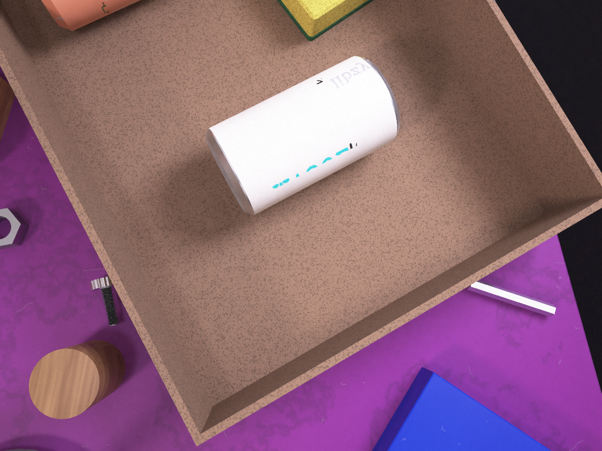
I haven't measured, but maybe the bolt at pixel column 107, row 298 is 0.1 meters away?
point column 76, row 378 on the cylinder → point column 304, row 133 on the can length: 0.204 meters
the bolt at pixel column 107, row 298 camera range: 0.35 meters
